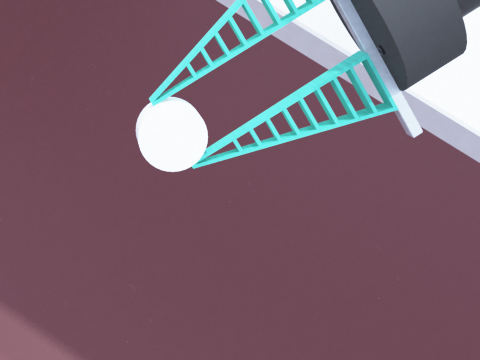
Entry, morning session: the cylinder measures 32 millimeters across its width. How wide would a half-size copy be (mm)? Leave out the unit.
16
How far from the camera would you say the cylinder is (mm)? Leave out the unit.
441
